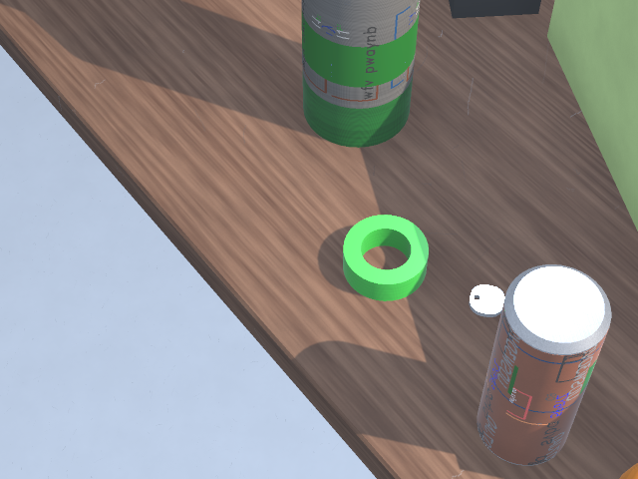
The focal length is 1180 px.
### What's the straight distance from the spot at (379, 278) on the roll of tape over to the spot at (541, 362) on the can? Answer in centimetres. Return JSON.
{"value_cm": 17}

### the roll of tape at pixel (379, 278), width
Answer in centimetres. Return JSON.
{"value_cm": 5}

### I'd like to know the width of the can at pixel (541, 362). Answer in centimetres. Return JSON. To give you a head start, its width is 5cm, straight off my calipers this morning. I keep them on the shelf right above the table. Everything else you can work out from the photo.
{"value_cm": 5}

